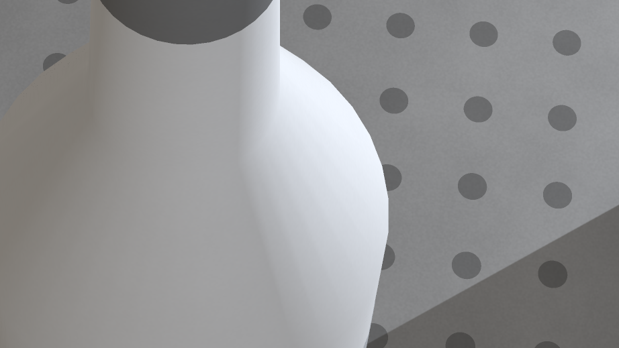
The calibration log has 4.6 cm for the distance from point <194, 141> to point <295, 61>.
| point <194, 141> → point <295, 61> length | 4.6 cm. |
